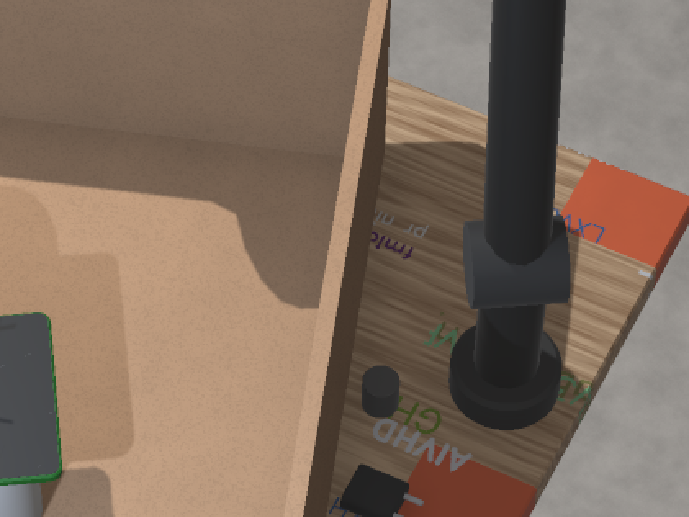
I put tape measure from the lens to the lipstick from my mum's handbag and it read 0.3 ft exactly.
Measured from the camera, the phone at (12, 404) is 8.4 ft away.
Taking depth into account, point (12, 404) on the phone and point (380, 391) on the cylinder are 1 ft apart.
